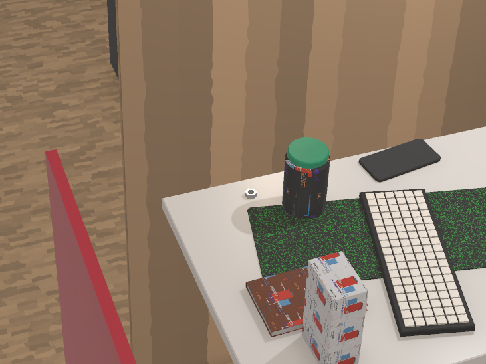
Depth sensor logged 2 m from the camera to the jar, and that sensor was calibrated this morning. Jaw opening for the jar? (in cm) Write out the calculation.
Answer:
Depth ≈ 200.0 cm (from the question)
Opposite edges: (284, 176), (328, 179)
Span in pixels = sqrt((328 - 284)^2 + (179 - 176)^2) = 44 px
Focal length ≈ 1080 px
Physical span = depth * span in pixels / focal length = 200.0 * 44 / 1080 = 8.1 cm
